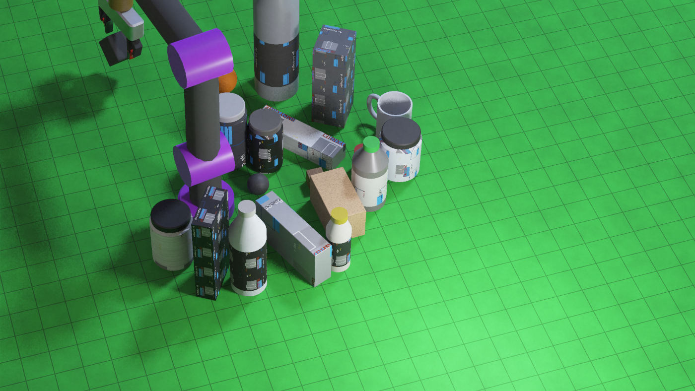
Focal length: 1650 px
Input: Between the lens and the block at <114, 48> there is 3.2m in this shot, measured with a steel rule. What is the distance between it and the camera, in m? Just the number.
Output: 3.2
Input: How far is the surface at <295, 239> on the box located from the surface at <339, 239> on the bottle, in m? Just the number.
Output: 0.08
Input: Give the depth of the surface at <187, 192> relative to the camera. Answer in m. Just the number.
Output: 3.06
